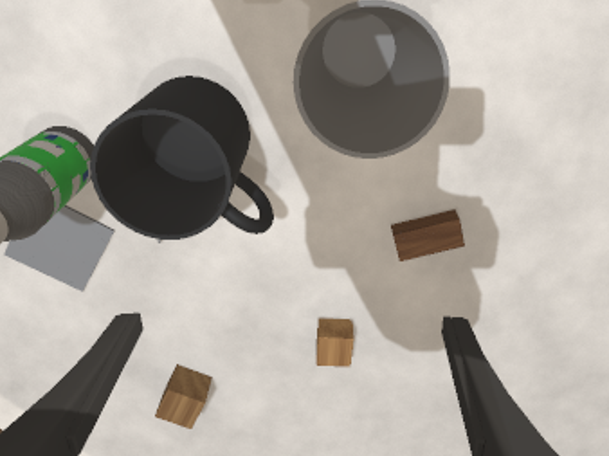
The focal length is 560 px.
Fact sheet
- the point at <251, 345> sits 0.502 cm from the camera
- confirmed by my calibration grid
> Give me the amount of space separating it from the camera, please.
About 0.502 meters, going by the photo. Is 0.502 cm a typo?
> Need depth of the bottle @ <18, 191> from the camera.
~0.334 meters.
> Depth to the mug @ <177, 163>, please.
~0.424 meters.
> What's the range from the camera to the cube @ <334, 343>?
~0.462 meters.
